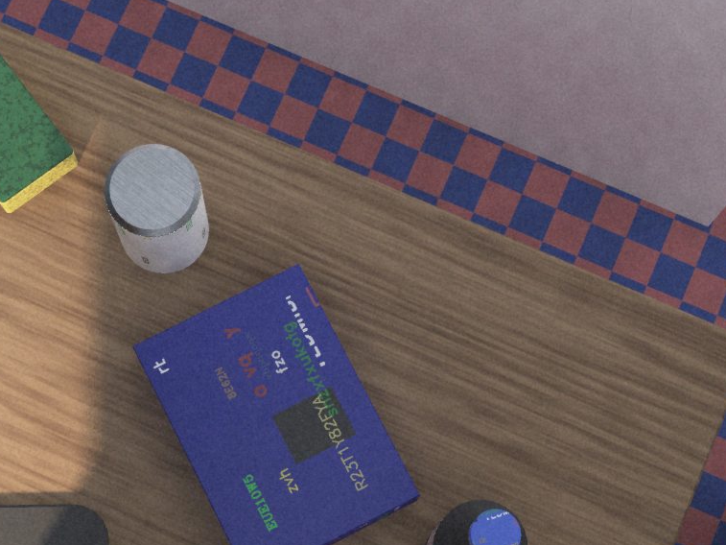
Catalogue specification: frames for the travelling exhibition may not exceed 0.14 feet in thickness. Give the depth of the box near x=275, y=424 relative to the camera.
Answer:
about 4.3 feet
